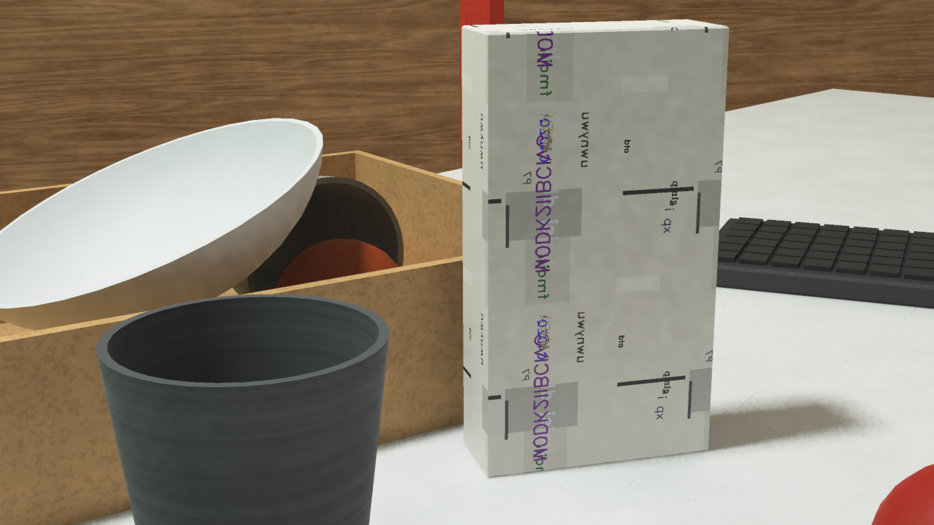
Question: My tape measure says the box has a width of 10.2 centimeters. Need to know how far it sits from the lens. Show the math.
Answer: Real size = 10.2 cm, as given
Opposite edges: (463, 249), (718, 247)
Apparent size = √((718 − 463)² + (249 − 247)²) = 255 px
Focal length ≈ 1260 px
Depth = focal length × real size ÷ apparent size = 1260 × 10.2 ÷ 255 = 50.4 cm
